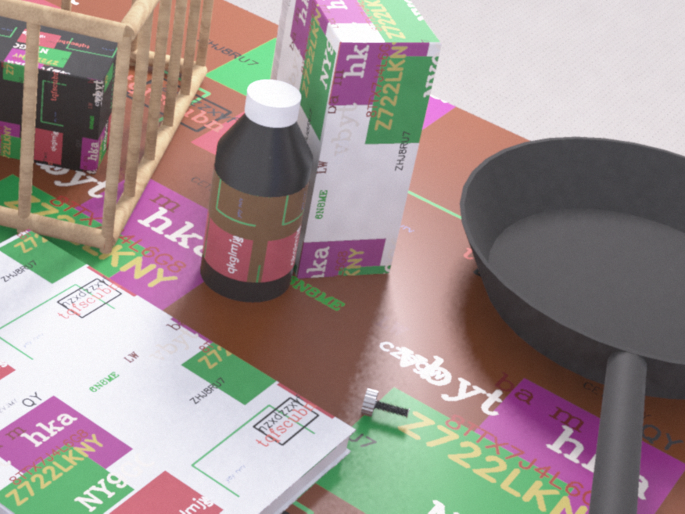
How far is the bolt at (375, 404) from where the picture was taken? 766 mm
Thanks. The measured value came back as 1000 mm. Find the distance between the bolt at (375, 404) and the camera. 1000 mm
